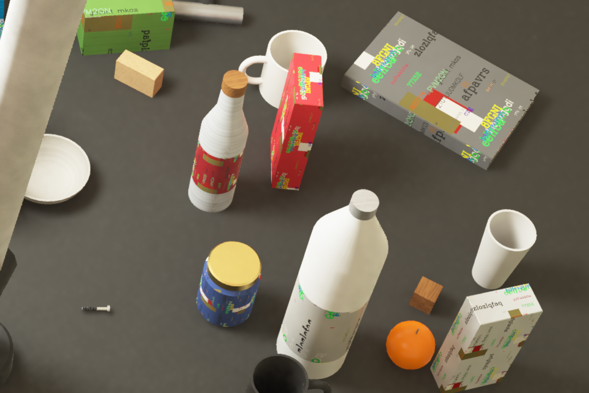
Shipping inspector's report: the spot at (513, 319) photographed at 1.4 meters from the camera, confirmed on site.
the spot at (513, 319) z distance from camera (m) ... 1.4
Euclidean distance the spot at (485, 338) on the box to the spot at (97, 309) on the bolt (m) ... 0.4
